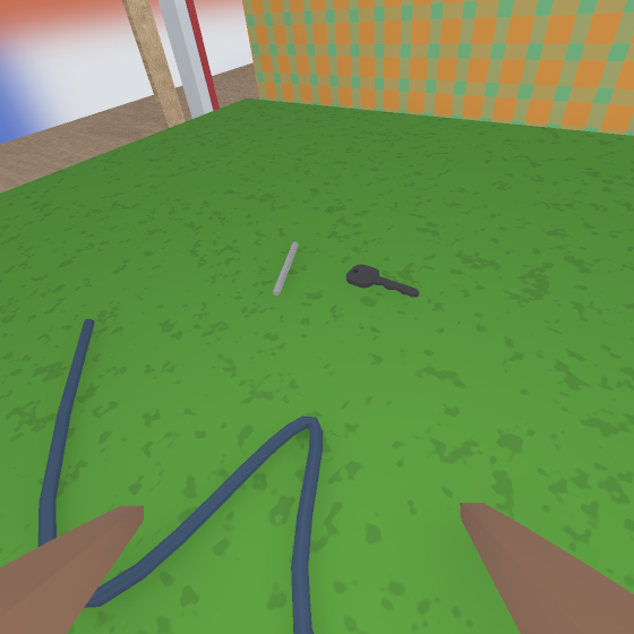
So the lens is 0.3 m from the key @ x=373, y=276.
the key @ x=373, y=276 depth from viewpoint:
0.3 m
